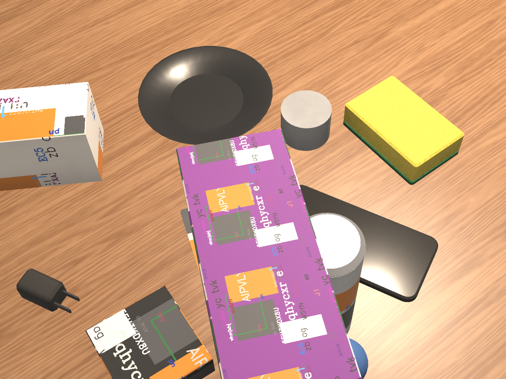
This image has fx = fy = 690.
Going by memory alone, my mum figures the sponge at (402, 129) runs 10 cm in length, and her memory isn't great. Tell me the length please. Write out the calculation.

Depth ≈ 69.5 cm
Endpoints: (363, 92), (442, 164)
Span in the image = √((442 - 363)² + (164 - 92)²) = 107 px
Physical span = depth · span in the image / focal length = 69.5 · 107 / 690 = 10.8 cm
